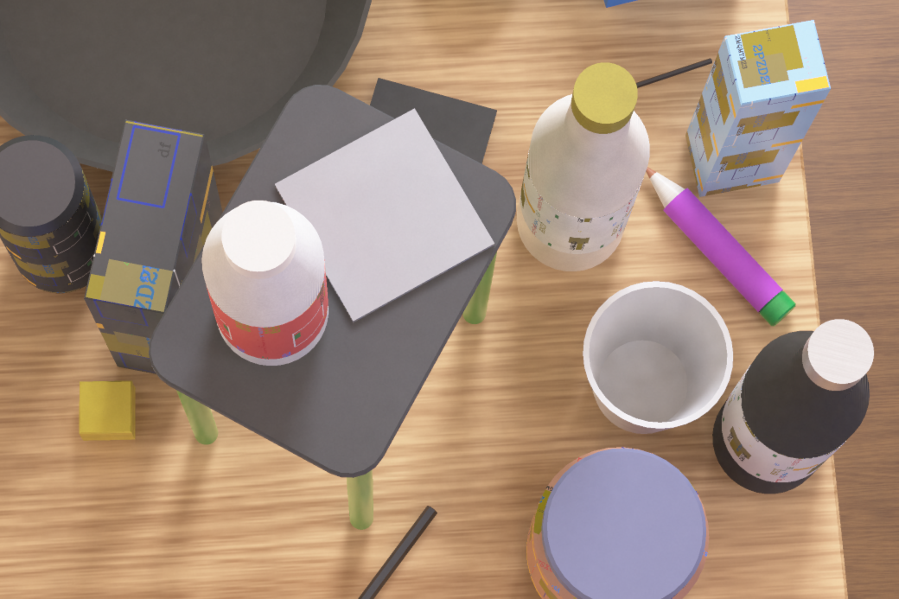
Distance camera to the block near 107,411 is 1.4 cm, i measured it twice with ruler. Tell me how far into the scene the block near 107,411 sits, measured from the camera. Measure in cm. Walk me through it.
1.4 cm can't be right, so I'll go by the picture.
Real size ~ 3.0 cm
Edge pixels: (79, 410), (135, 410)
Size in pixels = 135 - 79 = 56 px
Focal length ~ 2600 px
Depth = focal length * real size / size in pixels = 2600 * 3.0 / 56 = 139.3 cm
